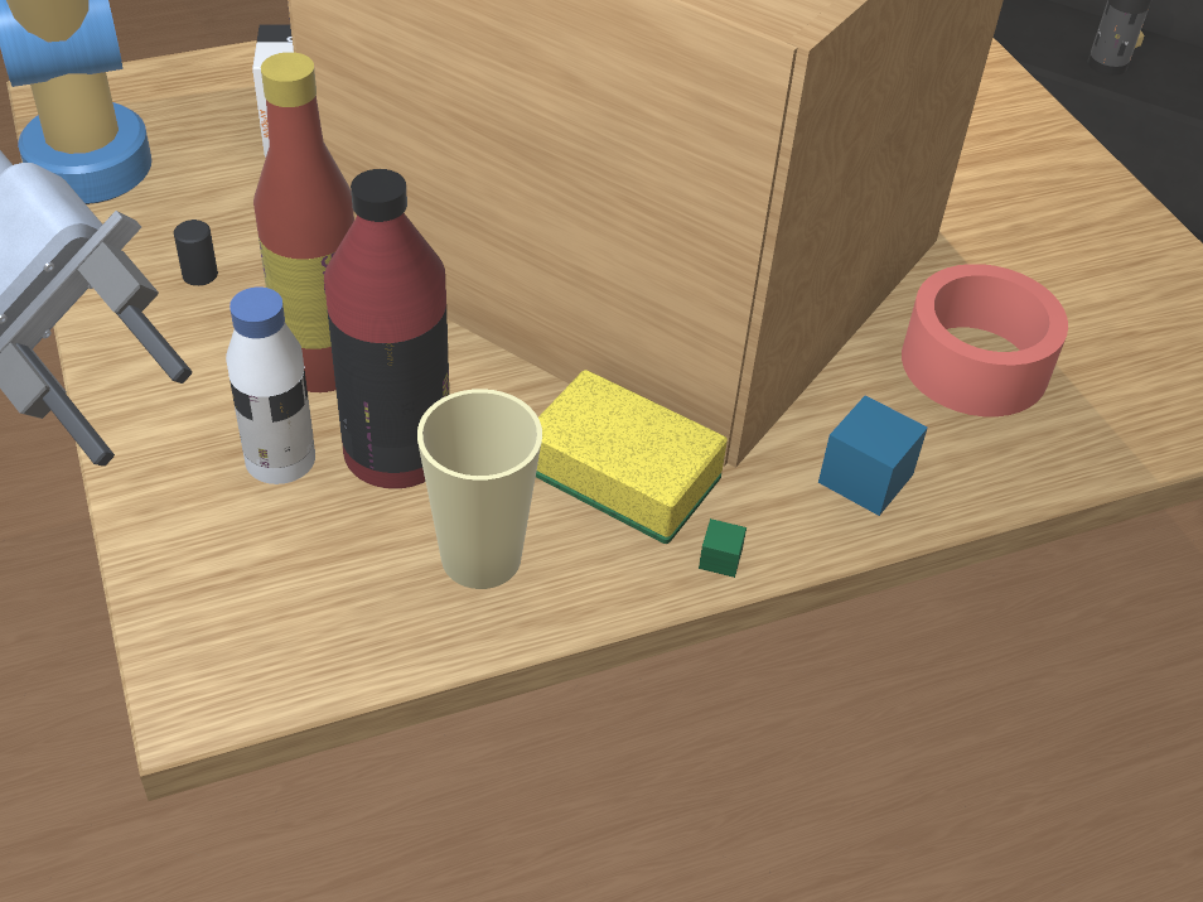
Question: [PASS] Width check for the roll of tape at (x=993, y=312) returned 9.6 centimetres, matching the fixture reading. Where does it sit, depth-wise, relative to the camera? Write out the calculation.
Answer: Physical span = 9.6 cm, as given
Opposite edges: (912, 316), (1055, 364)
Span in pixels = sqrt((1055 - 912)^2 + (364 - 316)^2) = 151 px
Focal length ≈ 1480 px
Distance = focal length * physical span / span in pixels = 1480 * 9.6 / 151 = 94.1 cm
